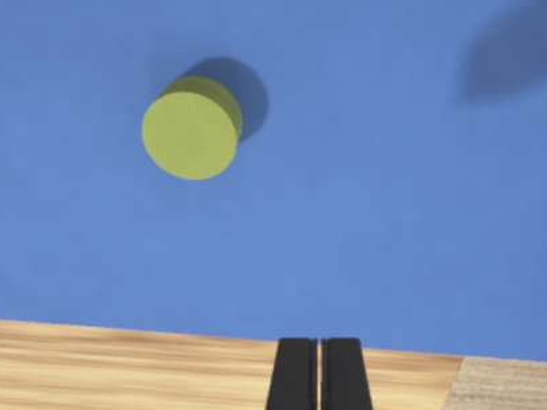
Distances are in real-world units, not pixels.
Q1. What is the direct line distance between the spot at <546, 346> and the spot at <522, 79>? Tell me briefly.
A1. Roughly 166 millimetres in a straight line.

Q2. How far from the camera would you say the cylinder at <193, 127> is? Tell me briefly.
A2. 201 millimetres from the camera.

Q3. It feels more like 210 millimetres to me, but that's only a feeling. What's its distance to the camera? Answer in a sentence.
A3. Its depth is about 201 millimetres.

